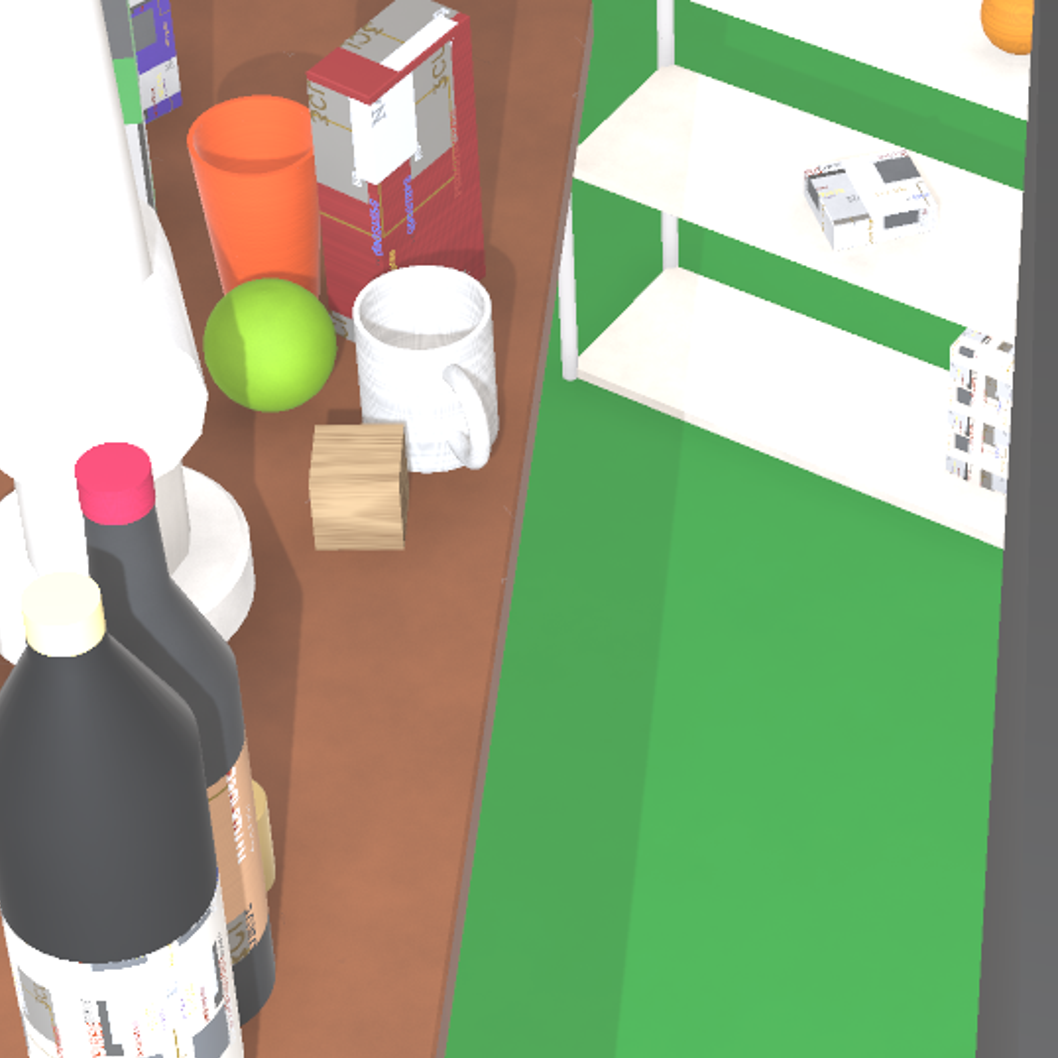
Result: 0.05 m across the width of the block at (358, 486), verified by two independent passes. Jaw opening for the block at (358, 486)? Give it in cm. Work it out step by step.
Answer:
Real size = 5.0 cm, as given
Answer: 5.0 cm
